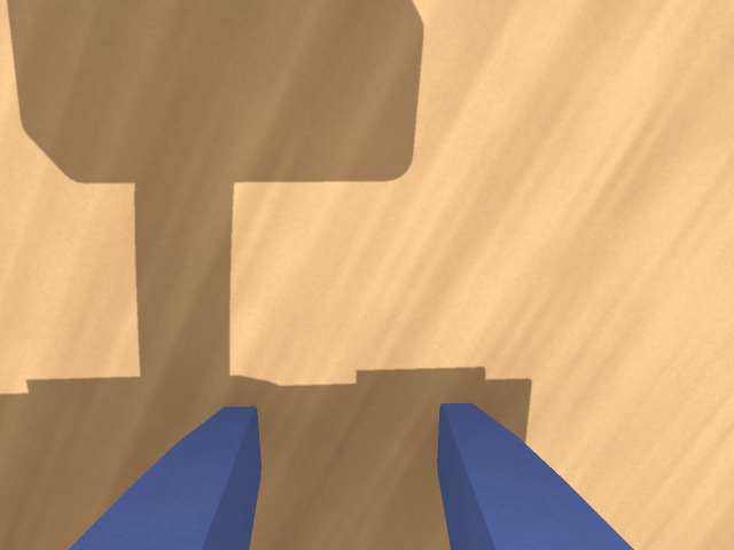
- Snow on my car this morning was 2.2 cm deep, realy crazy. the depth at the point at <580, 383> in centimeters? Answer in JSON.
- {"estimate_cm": 11.1}
